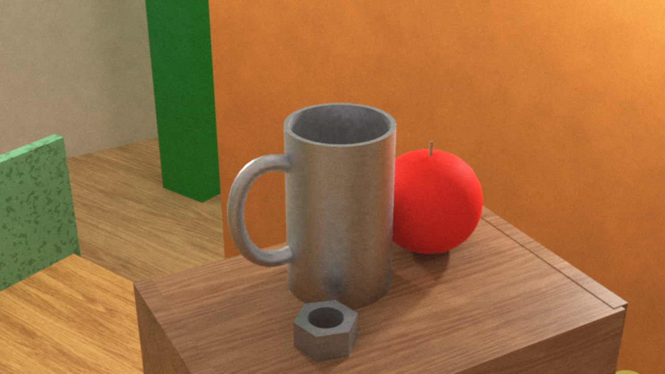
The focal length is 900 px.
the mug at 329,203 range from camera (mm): 504
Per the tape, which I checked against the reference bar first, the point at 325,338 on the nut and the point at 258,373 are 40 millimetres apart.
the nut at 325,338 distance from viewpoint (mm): 483
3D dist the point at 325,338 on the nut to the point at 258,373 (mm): 40
